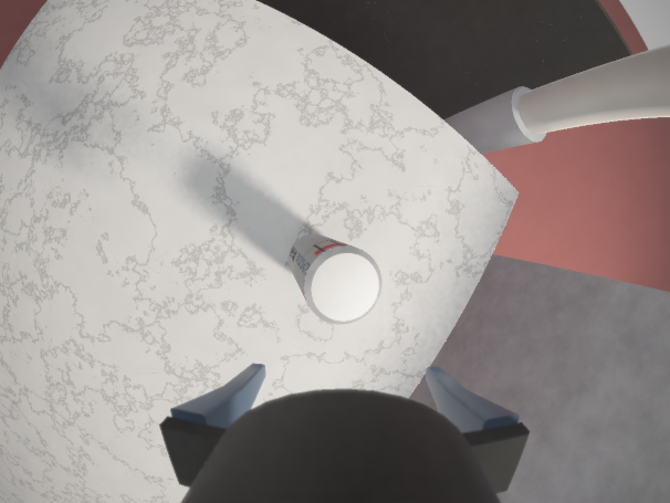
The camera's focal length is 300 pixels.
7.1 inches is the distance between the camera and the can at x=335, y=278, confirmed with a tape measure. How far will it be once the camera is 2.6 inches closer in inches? 4.5 inches.
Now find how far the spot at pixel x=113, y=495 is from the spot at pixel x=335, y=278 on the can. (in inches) About 21.2 inches.
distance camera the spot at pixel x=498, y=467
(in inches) About 2.2 inches.
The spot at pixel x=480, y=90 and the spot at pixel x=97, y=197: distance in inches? About 27.9 inches.
